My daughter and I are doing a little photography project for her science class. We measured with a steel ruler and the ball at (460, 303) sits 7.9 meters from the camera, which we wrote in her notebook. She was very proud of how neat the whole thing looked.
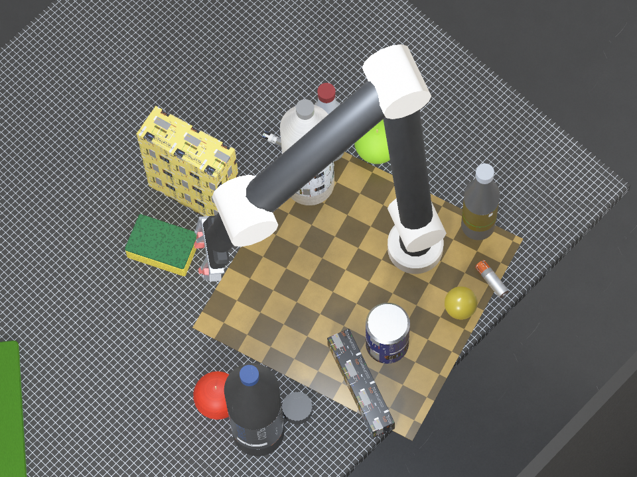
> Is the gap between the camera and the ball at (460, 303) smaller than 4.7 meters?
No
